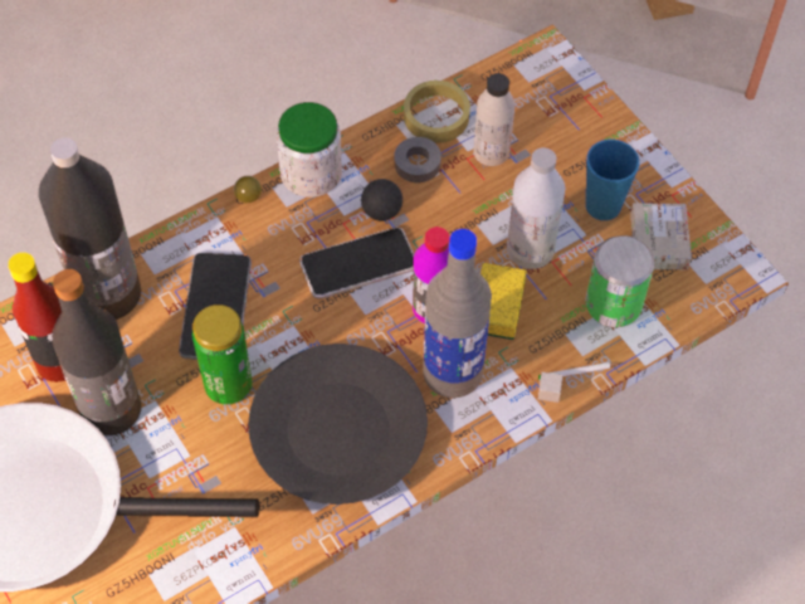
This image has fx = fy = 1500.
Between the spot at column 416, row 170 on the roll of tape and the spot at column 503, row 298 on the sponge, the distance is 0.8 feet.
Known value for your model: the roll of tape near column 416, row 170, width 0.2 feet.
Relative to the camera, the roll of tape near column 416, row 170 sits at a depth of 6.4 feet.
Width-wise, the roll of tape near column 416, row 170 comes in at 0.2 feet.
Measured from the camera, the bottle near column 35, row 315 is 5.6 feet away.
